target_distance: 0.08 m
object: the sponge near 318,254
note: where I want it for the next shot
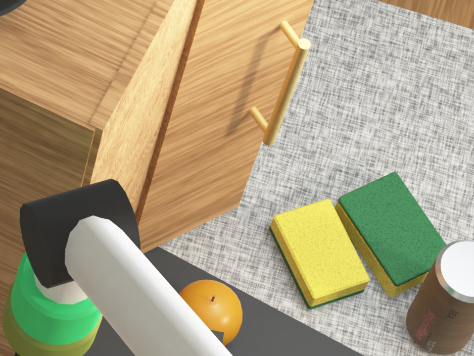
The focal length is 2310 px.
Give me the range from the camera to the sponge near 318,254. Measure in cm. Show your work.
Real span ≈ 9.9 cm
Edge pixels: (297, 208), (341, 299)
Span in pixels = √((341 − 297)² + (299 − 208)²) = 101 px
Depth = focal length × real span / span in pixels = 2310 × 9.9 / 101 = 226.4 cm
